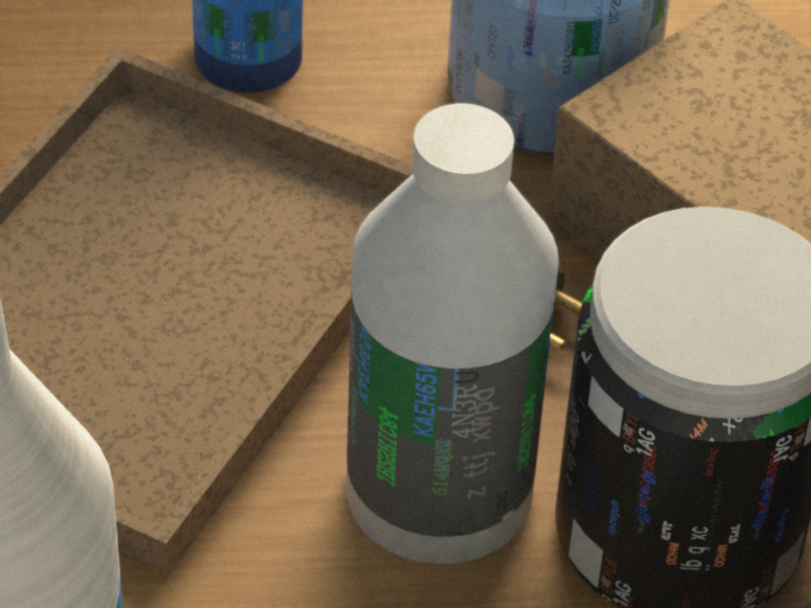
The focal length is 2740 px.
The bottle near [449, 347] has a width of 63 mm.
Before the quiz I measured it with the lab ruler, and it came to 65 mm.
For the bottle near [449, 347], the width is 65 mm.
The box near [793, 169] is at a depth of 1004 mm.
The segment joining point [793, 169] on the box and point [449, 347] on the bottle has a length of 193 mm.
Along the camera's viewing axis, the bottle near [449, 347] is 868 mm out.
